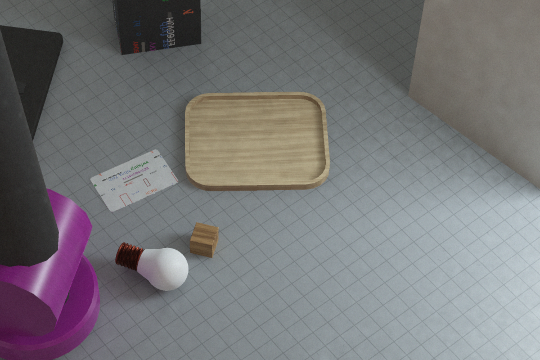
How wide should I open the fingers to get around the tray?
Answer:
0.16 m.
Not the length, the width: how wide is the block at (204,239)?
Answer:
0.03 m.
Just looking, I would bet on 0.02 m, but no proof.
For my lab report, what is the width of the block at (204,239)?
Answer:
0.03 m.
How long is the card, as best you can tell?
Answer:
0.09 m.
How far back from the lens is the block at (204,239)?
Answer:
1.48 m.
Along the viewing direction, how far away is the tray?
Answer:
1.58 m.
